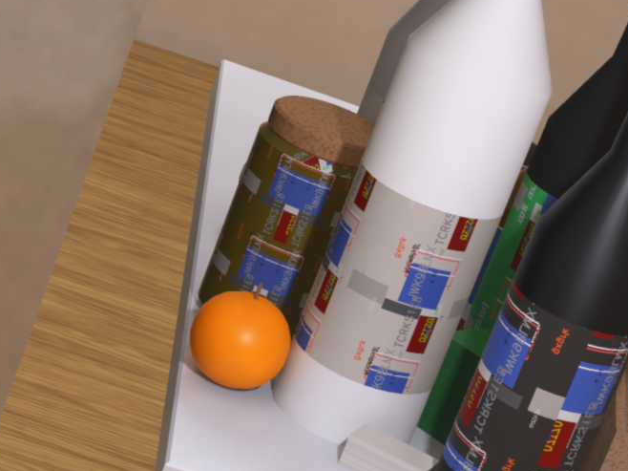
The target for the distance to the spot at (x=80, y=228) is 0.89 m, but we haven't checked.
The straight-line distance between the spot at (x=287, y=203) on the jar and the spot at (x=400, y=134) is 0.14 m.
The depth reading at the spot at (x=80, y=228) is 4.19 m.
